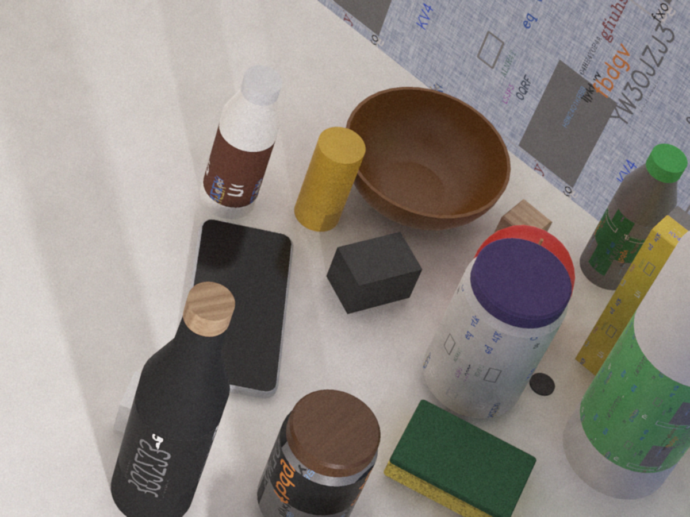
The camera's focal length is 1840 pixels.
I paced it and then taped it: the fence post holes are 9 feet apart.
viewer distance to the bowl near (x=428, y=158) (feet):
5.2
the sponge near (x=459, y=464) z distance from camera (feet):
4.5
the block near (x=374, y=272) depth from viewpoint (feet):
4.7
